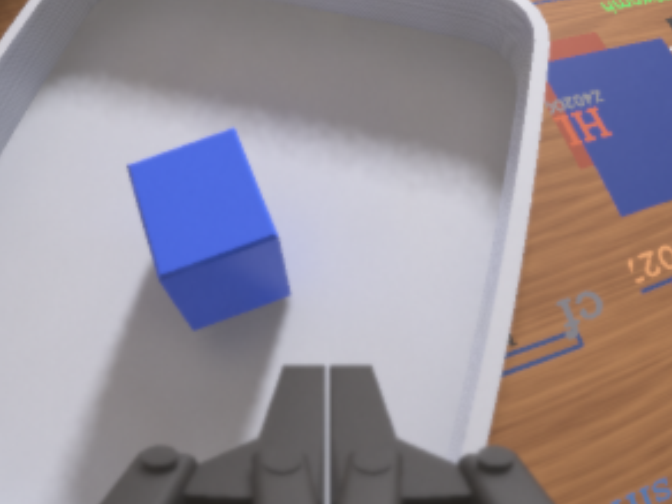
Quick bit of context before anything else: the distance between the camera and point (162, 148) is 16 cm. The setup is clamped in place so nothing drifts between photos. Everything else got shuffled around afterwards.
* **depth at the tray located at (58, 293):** 14.4 cm
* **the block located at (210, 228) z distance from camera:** 11.6 cm
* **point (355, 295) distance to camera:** 14.4 cm
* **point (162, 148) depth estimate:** 16 cm
